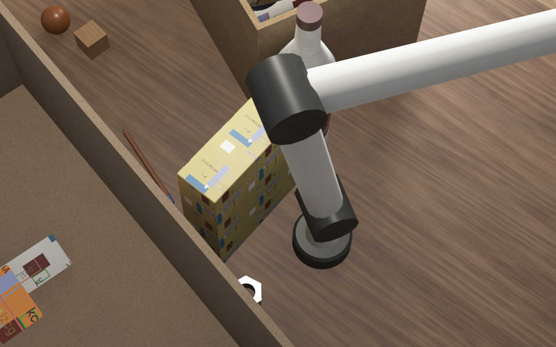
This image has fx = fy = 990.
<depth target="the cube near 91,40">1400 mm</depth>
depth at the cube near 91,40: 1400 mm
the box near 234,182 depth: 1119 mm
